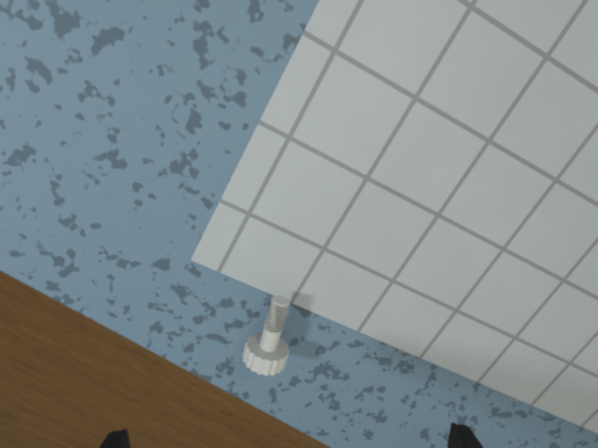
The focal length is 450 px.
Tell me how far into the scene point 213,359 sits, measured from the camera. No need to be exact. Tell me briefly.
8 in, roughly.

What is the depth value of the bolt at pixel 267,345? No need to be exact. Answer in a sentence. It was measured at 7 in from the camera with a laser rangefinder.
The camera is 7 in from the bolt at pixel 267,345.

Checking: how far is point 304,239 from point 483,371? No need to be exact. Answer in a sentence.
I get 4 in.

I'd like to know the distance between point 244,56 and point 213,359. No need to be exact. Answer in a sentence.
It comes to 5 in.

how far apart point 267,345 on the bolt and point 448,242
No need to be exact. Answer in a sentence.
It comes to 3 in.

